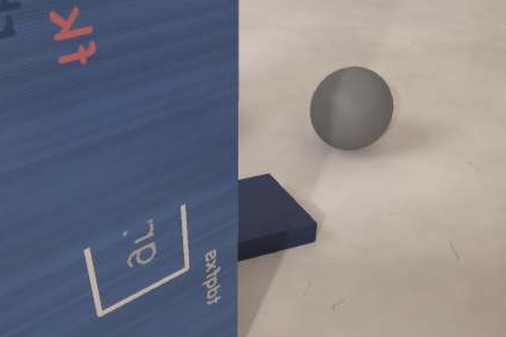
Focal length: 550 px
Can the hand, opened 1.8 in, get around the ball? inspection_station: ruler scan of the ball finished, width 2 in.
no

